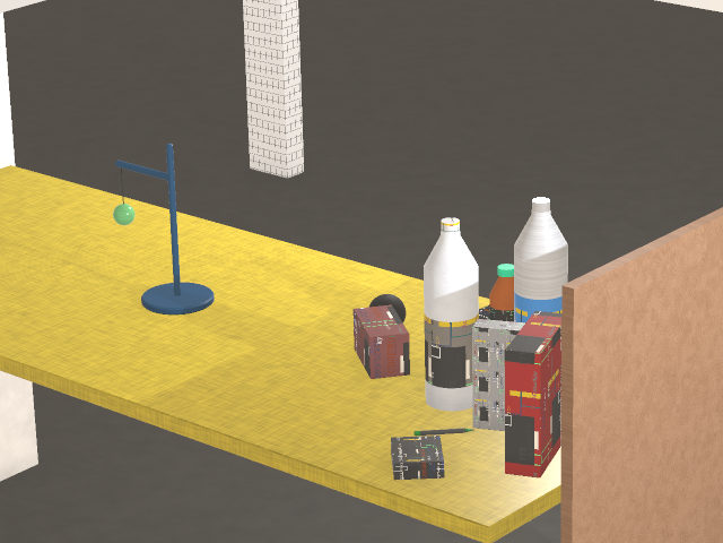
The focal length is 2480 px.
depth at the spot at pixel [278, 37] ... 7.18 m
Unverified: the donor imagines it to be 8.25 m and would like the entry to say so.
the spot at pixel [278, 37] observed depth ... 7.18 m
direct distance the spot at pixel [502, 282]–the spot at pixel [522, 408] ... 0.45 m
